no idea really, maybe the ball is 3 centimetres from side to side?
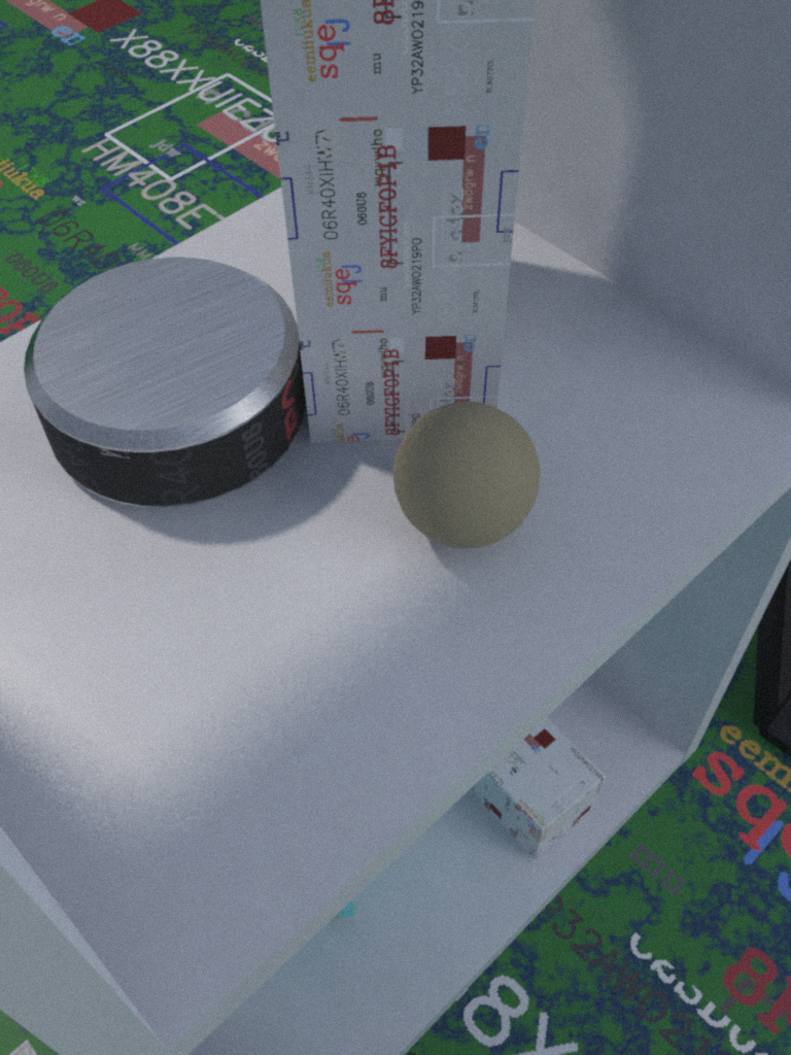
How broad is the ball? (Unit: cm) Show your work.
Distance ≈ 30.0 cm
Opposite edges: (400, 507), (531, 442)
Apparent size = √((531 - 400)² + (507 - 442)²) = 146 px
Focal length ≈ 1060 px
Real size = distance × apparent size / focal length = 30.0 × 146 / 1060 = 4.1 cm
